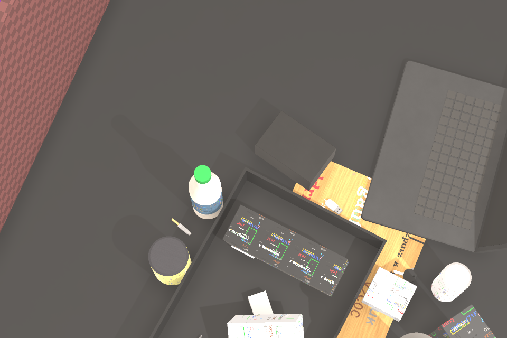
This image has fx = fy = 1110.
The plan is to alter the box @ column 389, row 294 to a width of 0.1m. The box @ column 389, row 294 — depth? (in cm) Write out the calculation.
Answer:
Actual size ≈ 7.8 cm
Opposite edges: (370, 284), (408, 304)
Size in the image = √((408 - 370)² + (304 - 284)²) = 43 px
Depth = focal length × actual size / size in the image = 1110 × 7.8 / 43 = 201.3 cm
